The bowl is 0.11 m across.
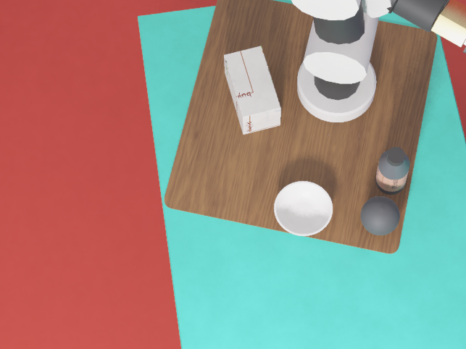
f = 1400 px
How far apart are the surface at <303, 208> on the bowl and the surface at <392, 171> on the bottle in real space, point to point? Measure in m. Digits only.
0.2
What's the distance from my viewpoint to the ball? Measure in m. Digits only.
2.68
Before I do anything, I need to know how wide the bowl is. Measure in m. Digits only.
0.11
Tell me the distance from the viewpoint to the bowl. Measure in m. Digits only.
2.76
